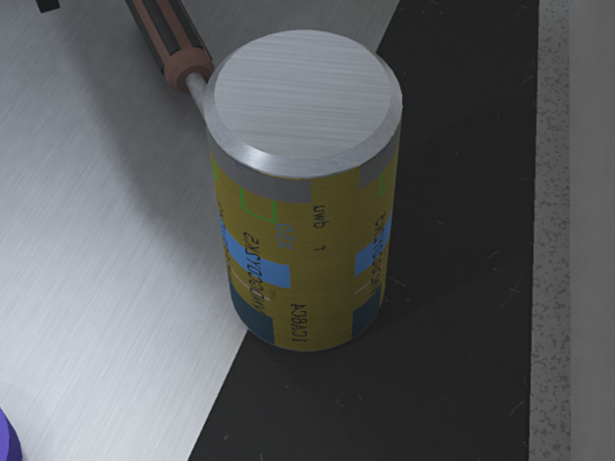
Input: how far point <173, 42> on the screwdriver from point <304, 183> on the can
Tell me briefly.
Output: Around 193 mm, point to point.
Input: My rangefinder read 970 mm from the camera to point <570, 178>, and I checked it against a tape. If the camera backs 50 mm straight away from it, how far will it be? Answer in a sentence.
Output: Going by the figure you gave, it's 1020 mm.
